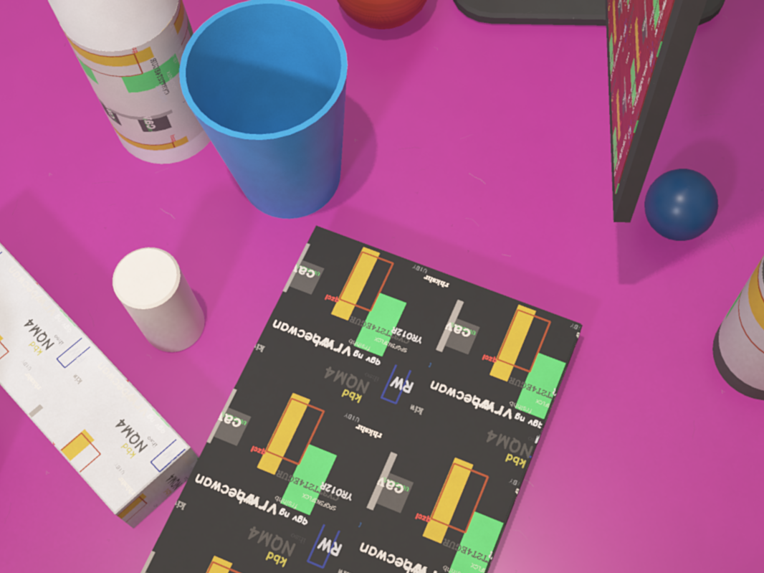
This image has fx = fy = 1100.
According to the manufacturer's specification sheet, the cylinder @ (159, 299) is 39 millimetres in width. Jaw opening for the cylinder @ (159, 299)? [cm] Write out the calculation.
True size = 3.9 cm (from the question)
So the width is 3.9 cm.
